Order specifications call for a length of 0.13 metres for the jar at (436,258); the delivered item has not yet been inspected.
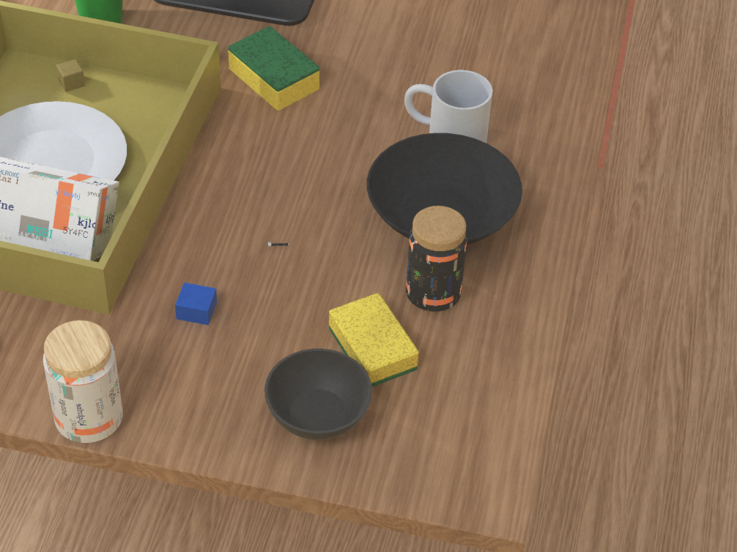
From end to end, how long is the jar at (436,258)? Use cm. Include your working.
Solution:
Distance ~ 178.2 cm
Edge pixels: (433, 311), (440, 206)
Span in pixels = sqrt((440 - 433)**2 + (311 - 206)**2) = 105 px
Focal length ~ 1610 px
Real span = distance * span in pixels / focal length = 178.2 * 105 / 1610 = 11.6 cm
